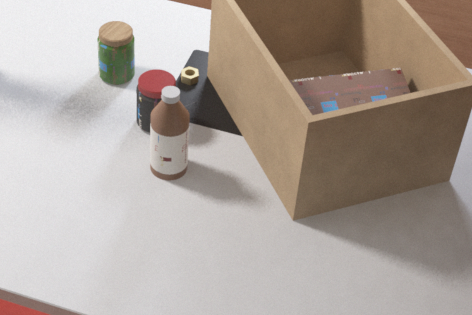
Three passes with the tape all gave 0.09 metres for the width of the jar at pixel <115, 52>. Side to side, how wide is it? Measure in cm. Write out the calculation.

True span = 9.0 cm (given)
Answer: 9.0 cm
